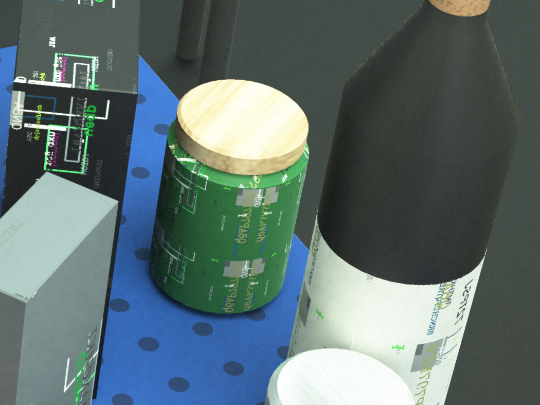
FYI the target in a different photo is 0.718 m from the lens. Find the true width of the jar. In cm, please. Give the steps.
Depth: about 122.4 cm
Edge pixels: (160, 186), (298, 207)
Span in pixels = sqrt((298 - 160)^2 + (207 - 186)^2) = 140 px
Focal length: about 2130 px
Physical span = depth * span in pixels / focal length = 122.4 * 140 / 2130 = 8.0 cm
